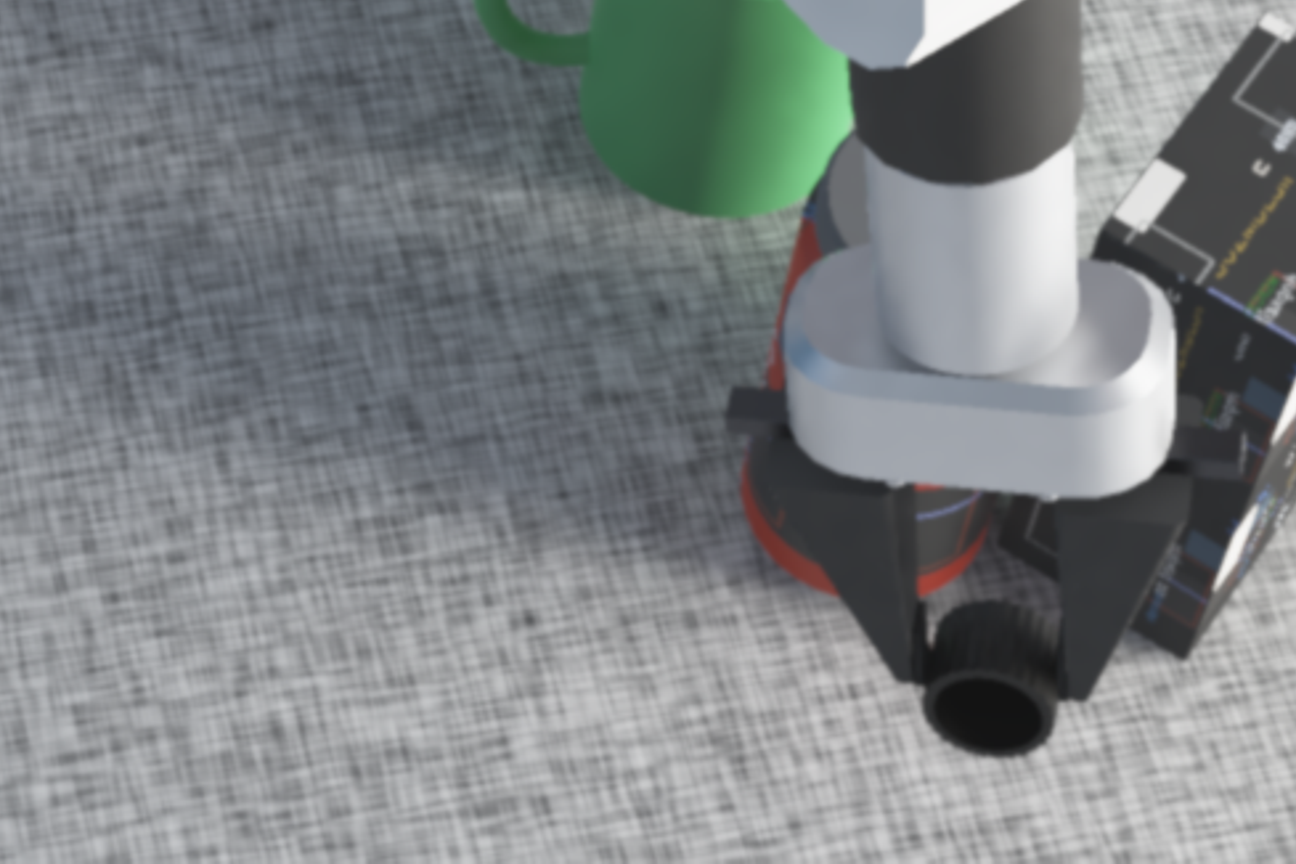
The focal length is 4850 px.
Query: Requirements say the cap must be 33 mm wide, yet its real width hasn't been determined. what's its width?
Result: 30 mm
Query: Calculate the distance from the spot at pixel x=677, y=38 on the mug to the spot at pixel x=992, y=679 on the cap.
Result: 262 mm
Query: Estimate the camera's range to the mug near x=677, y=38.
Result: 1380 mm
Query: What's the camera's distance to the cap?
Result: 1167 mm
